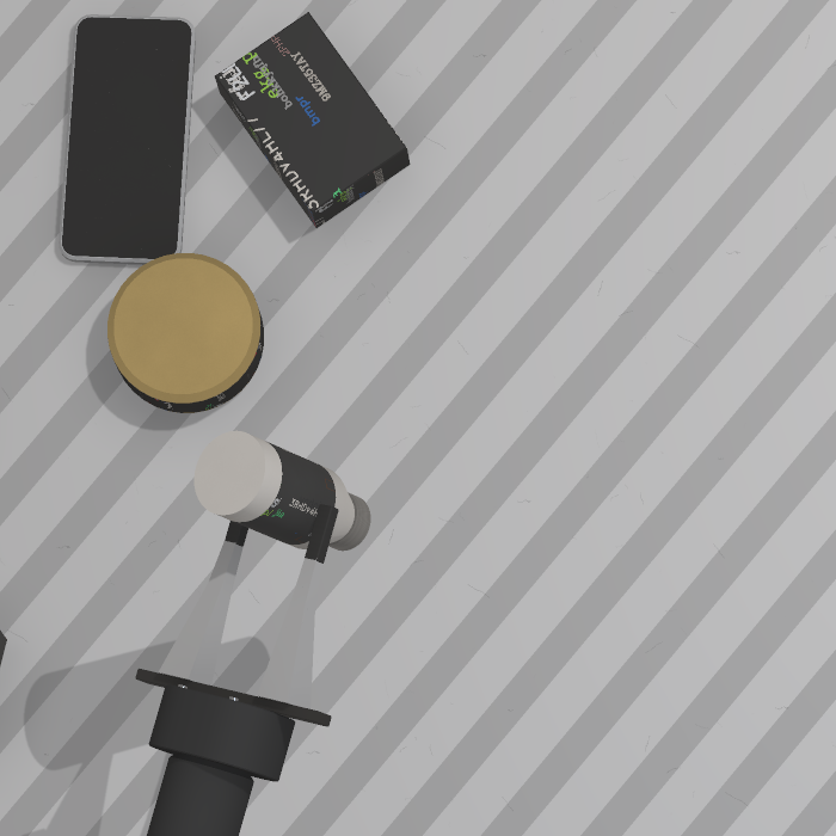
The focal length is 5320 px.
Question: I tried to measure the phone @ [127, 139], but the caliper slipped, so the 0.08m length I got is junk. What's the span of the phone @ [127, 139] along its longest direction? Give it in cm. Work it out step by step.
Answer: Distance from the camera ~ 297.9 cm
Edge pixels: (119, 263), (135, 15)
Apparent size = sqrt((135 - 119)**2 + (263 - 15)**2) = 249 px
Actual size = distance from the camera * apparent size / focal length = 297.9 * 249 / 5320 = 13.9 cm
